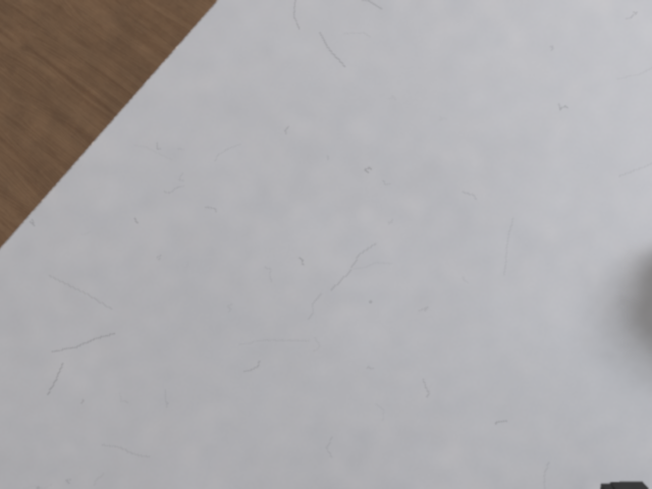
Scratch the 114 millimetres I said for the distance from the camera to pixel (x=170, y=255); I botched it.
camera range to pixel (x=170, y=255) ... 204 millimetres
